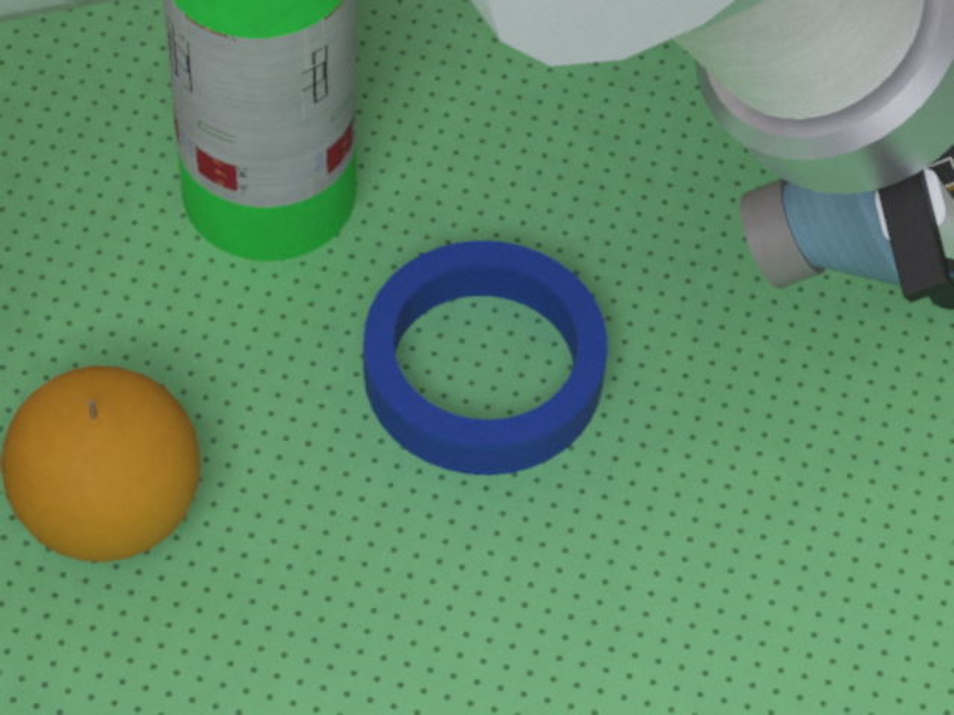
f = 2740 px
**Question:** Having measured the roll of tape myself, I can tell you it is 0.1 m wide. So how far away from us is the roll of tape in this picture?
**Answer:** The camera is separated from the roll of tape by 1.17 m.

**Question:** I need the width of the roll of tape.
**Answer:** In reality, the roll of tape is 0.1 m wide.

